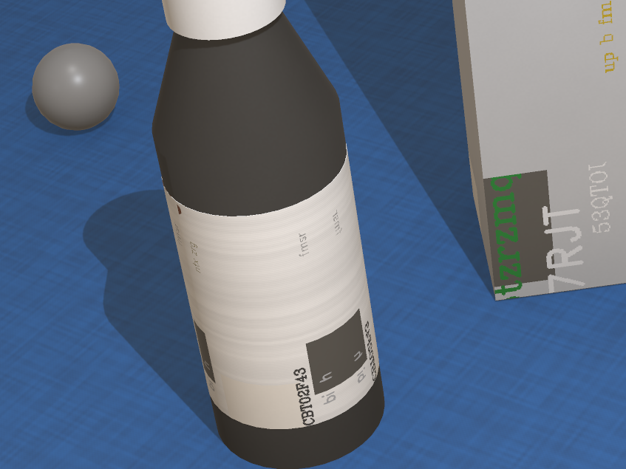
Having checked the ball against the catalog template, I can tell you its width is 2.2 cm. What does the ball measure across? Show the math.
True size = 2.2 cm (from the question)
Answer: 2.2 cm
